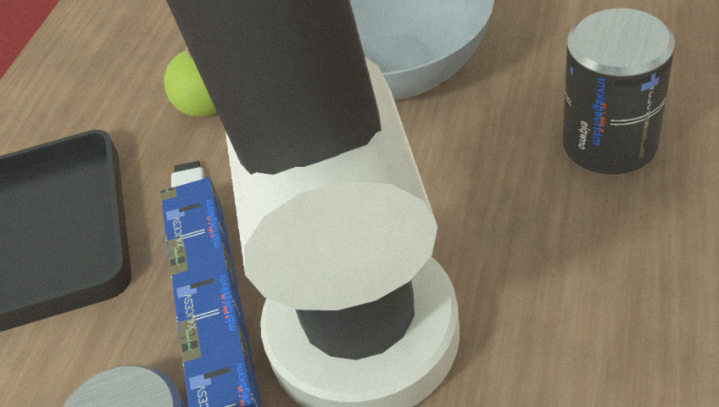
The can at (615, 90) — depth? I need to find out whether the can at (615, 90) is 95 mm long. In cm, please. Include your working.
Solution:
Actual size ~ 12.6 cm
Edges: (599, 174), (626, 8)
Size in pixels = sqrt((626 - 599)**2 + (174 - 8)**2) = 168 px
Focal length ~ 870 px
Depth = focal length * actual size / size in pixels = 870 * 12.6 / 168 = 65.2 cm
